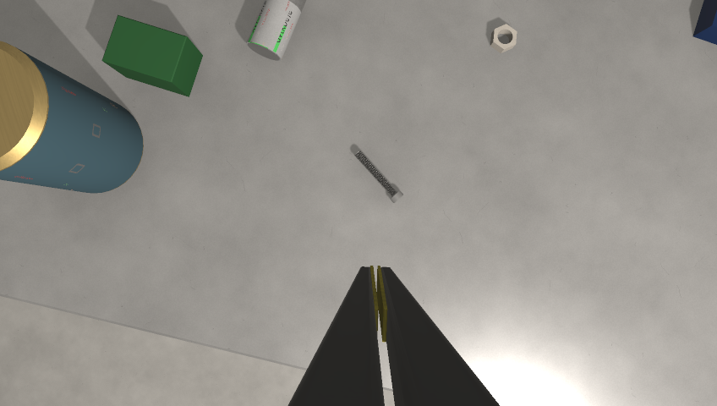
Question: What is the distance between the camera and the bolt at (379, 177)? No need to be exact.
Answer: The bolt at (379, 177) sits about 36 centimeters away.

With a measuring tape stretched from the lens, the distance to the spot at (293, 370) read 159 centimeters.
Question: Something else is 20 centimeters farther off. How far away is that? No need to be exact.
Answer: Going by the figure you gave, it's 179 centimeters.

